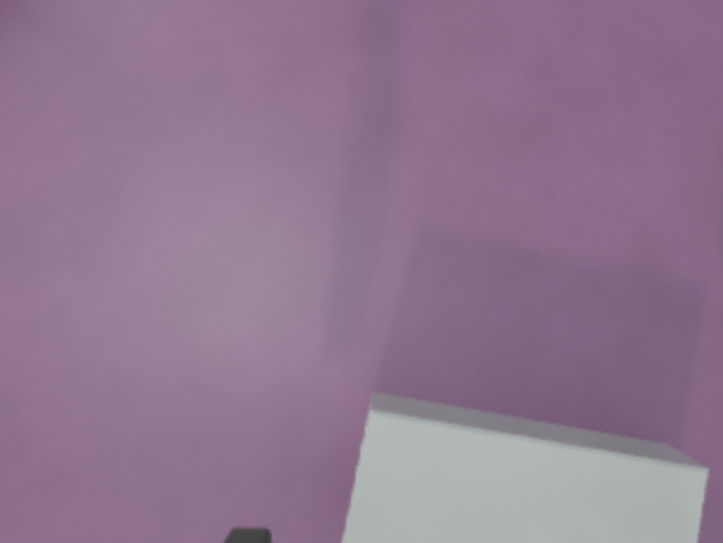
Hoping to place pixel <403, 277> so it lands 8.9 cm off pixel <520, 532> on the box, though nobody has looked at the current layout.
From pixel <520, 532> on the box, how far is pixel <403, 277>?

That's roughly 6.7 cm.

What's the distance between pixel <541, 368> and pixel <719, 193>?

roughly 7.2 cm

